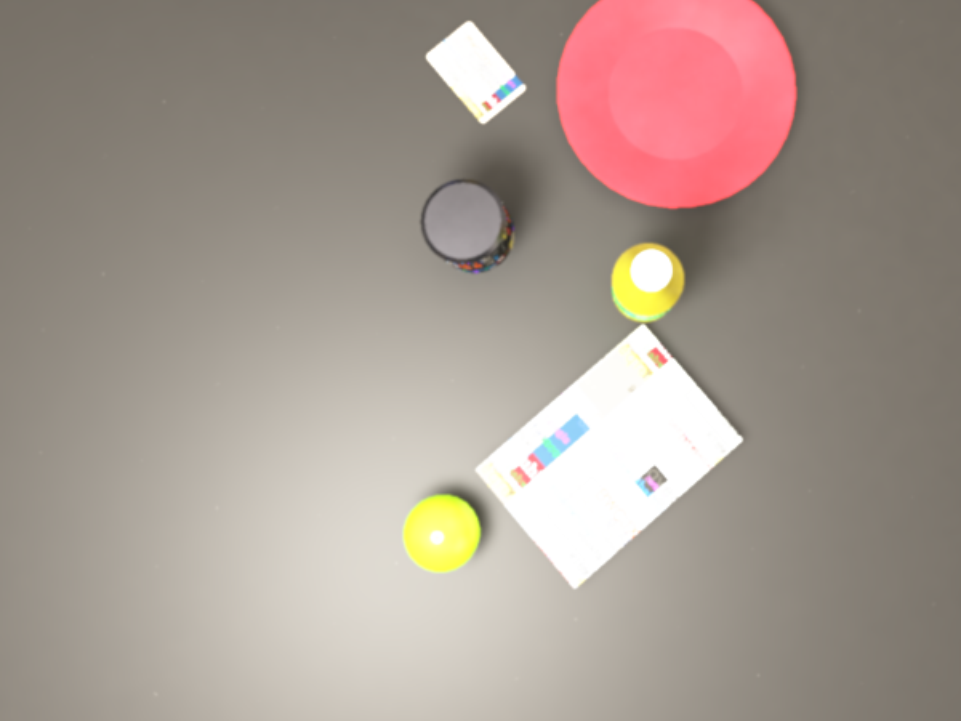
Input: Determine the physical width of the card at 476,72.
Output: 5.1 cm
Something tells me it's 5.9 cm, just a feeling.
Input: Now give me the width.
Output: 5.1 cm
